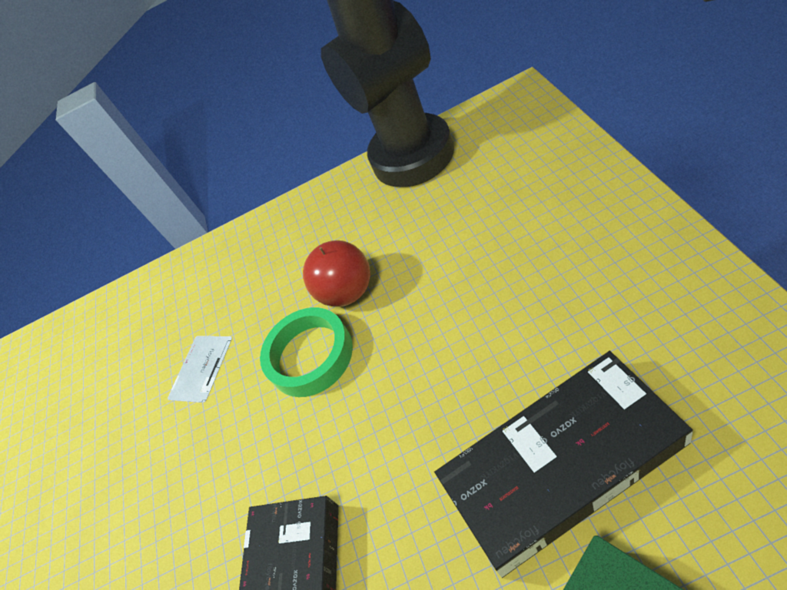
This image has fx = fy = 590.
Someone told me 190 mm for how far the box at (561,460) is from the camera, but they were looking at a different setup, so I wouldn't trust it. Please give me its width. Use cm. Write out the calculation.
Distance ≈ 47.7 cm
Endpoints: (528, 407), (599, 507)
Span in the image = √((599 − 528)² + (507 − 407)²) = 123 px
Physical span = distance × span in the image ÷ focal length = 47.7 × 123 ÷ 590 = 9.9 cm
